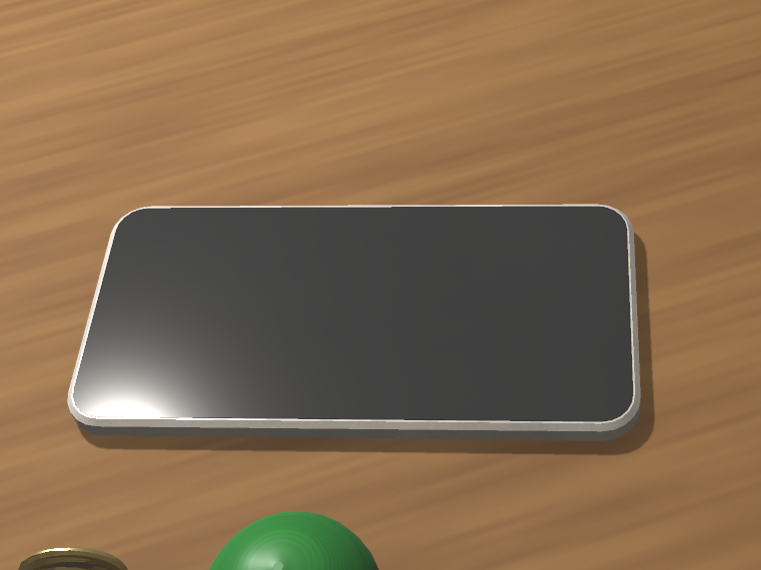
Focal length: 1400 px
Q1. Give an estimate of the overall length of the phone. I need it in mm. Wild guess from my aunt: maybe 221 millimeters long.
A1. Around 156 millimeters.

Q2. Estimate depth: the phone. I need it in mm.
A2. Around 394 millimeters.

